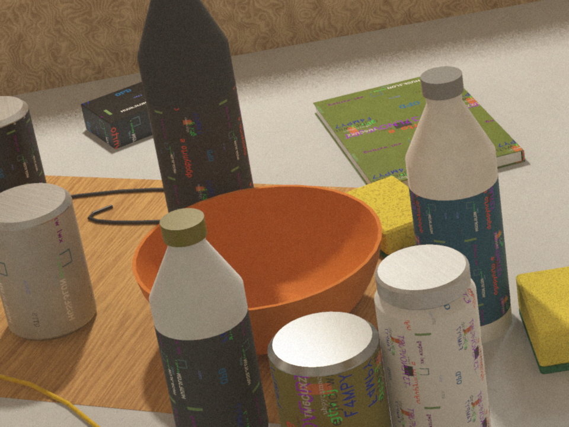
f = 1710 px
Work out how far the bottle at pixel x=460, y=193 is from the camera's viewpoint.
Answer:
122.8 cm.
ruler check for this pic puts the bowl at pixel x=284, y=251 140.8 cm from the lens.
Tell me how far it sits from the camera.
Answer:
140.8 cm.
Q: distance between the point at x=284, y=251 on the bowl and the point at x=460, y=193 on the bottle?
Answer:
22.4 cm.
